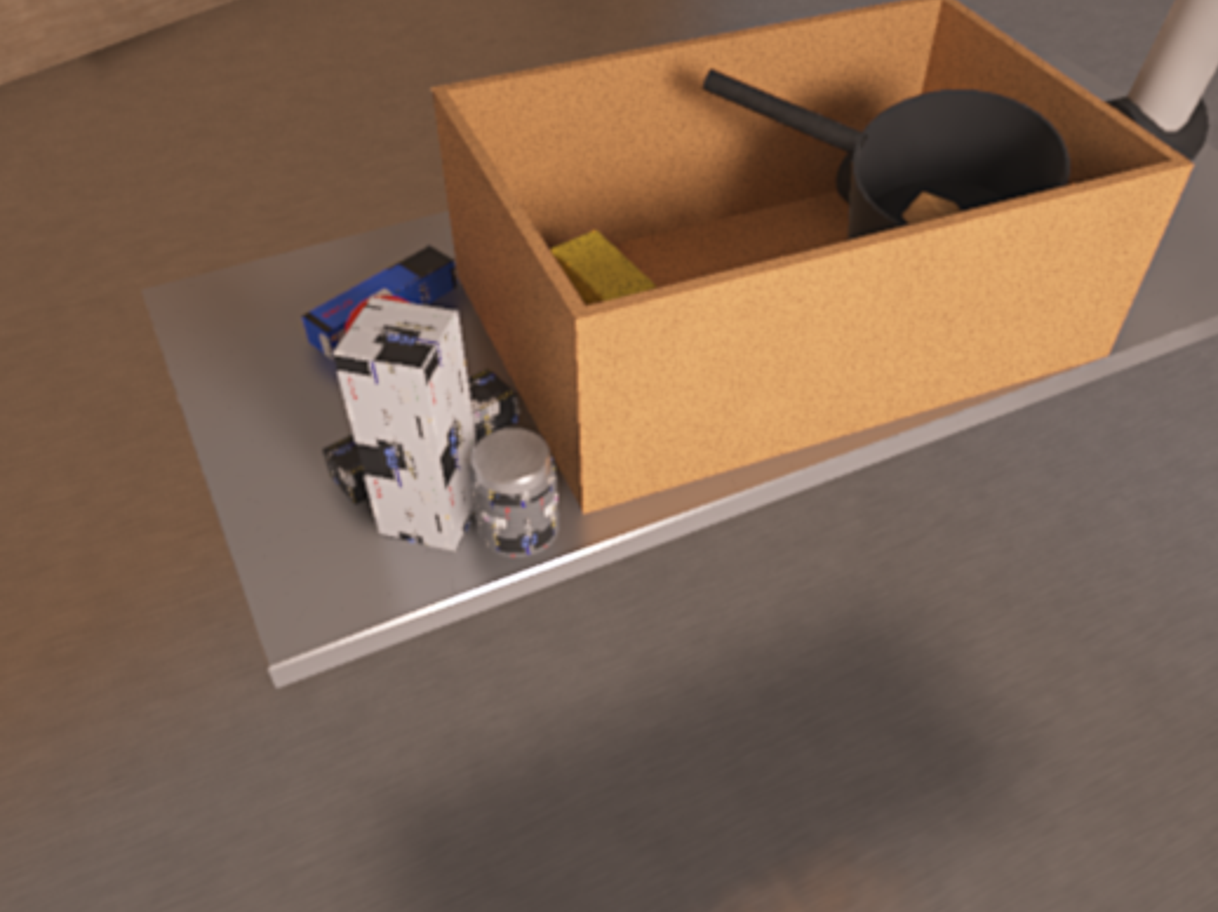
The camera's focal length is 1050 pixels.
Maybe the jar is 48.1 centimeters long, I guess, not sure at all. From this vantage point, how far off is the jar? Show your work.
True span ≈ 10.9 cm
Endpoints: (507, 431), (521, 555)
Apparent span = √((521 - 507)² + (555 - 431)²) = 125 px
Depth = focal length × true span / apparent span = 1050 × 10.9 / 125 = 91.6 cm
